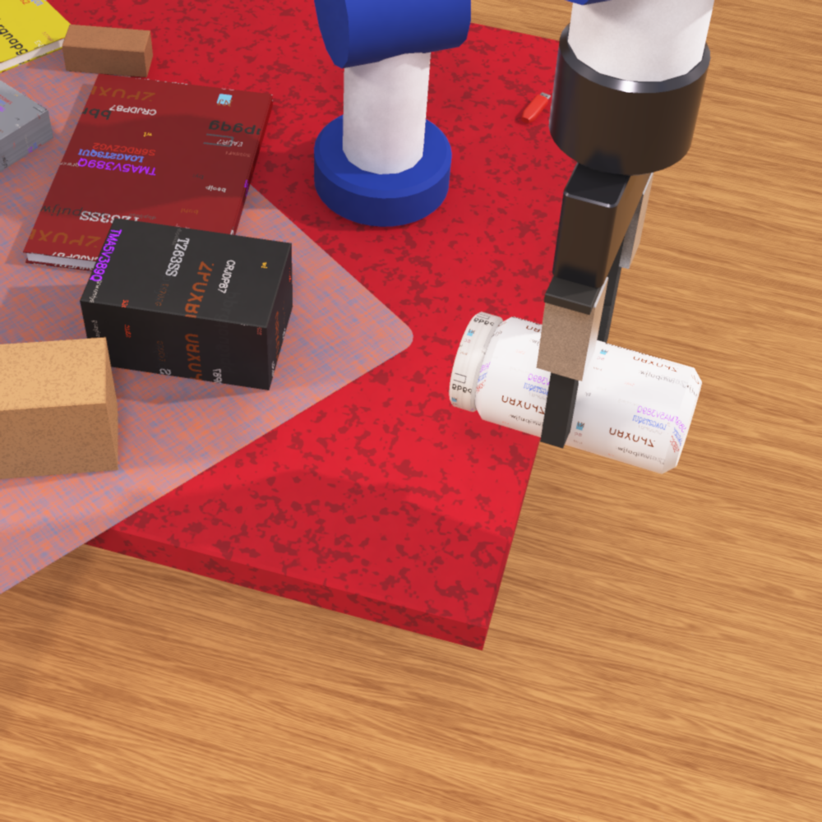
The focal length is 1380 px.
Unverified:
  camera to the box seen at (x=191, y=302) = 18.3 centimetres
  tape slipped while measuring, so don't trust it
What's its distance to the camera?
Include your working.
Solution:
True size: about 13.2 cm
Endpoints: (85, 288), (288, 317)
Apparent size = sqrt((288 - 85)^2 + (317 - 288)^2) = 205 px
Depth = focal length * true size / apparent size = 1380 * 13.2 / 205 = 88.9 cm
